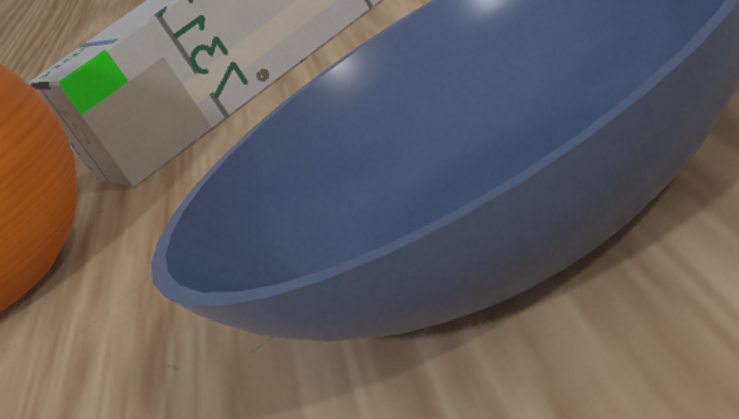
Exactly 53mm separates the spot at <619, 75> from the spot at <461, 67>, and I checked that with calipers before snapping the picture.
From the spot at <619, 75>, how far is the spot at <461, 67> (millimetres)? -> 53mm
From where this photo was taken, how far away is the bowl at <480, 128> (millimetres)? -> 371mm
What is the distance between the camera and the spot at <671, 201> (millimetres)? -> 289mm
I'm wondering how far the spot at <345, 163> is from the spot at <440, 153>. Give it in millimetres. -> 27mm
